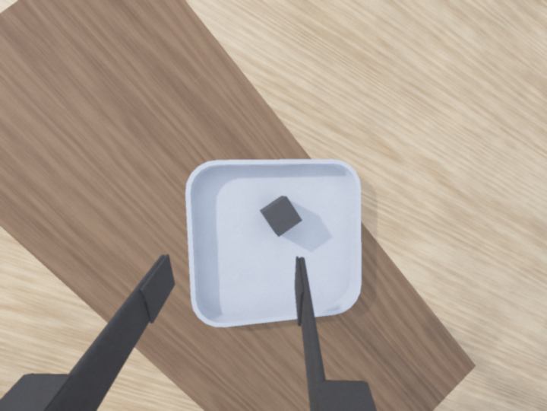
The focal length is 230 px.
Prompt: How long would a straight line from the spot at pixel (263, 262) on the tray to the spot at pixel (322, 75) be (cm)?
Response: About 18.9 cm

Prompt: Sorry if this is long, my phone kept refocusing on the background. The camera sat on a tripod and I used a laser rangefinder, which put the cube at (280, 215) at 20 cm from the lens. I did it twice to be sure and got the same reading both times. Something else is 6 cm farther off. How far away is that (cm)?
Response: 26 cm

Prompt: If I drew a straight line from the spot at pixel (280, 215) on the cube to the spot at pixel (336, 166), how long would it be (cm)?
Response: About 7.8 cm

